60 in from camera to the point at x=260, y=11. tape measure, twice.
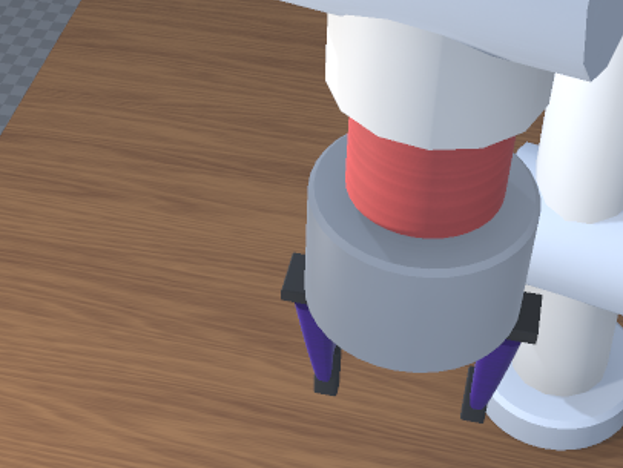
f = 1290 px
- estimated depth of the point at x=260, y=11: 60 in
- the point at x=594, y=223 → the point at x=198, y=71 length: 25.2 in
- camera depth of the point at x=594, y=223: 36.9 in
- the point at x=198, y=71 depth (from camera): 57.3 in
